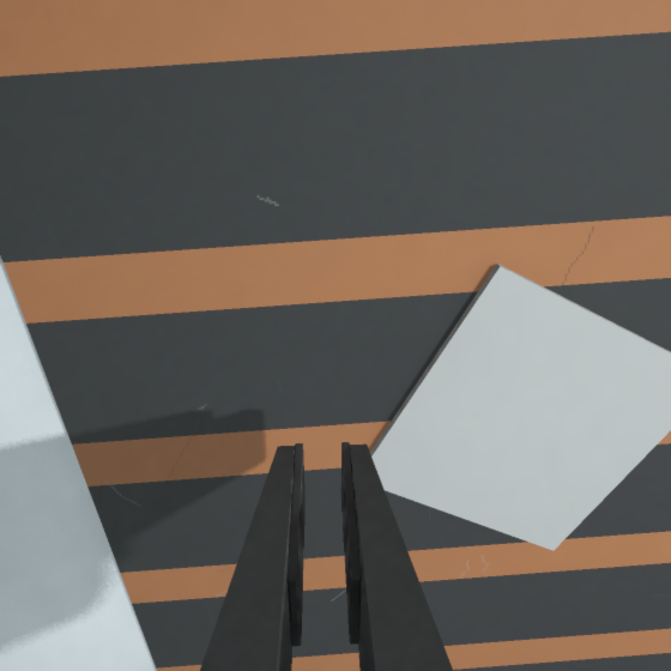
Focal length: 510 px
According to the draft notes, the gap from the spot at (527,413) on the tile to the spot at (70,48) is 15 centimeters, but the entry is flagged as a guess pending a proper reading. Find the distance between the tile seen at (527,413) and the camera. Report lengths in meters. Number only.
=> 0.133
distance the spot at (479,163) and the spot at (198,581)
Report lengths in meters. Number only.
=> 0.145
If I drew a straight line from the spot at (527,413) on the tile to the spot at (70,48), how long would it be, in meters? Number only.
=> 0.128
